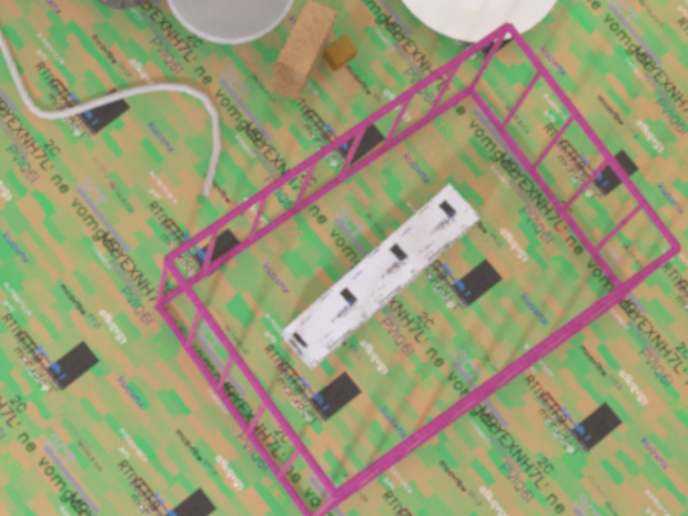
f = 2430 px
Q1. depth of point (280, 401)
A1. 2.16 m

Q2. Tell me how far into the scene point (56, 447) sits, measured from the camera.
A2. 2.13 m

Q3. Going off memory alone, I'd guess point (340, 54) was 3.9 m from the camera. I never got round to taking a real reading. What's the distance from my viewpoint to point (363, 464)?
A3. 2.16 m

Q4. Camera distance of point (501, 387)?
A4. 2.18 m

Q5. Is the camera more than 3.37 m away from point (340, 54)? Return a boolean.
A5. false

